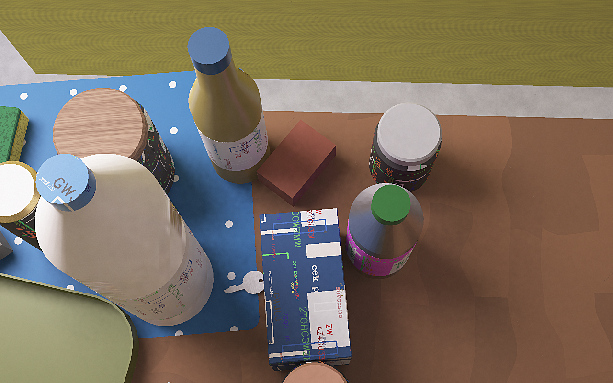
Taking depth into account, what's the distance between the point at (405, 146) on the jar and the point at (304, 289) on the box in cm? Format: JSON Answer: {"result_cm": 15.3}
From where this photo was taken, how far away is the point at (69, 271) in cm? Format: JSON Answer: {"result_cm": 48.8}
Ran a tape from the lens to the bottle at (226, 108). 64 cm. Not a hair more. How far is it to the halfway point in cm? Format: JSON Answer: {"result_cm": 32}
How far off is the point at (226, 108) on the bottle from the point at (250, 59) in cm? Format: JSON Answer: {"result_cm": 90.7}
